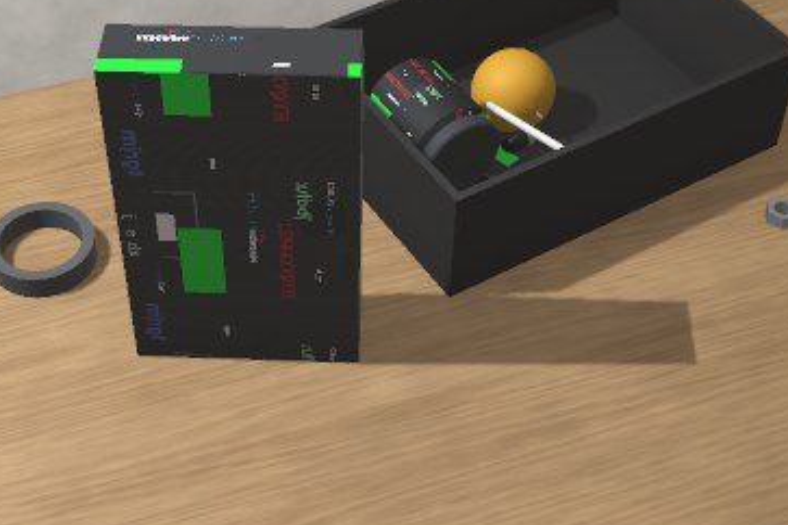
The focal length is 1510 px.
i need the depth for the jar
1314 millimeters
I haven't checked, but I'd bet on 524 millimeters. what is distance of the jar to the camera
1314 millimeters
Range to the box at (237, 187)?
1142 millimeters
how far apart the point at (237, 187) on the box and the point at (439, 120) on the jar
249 millimeters
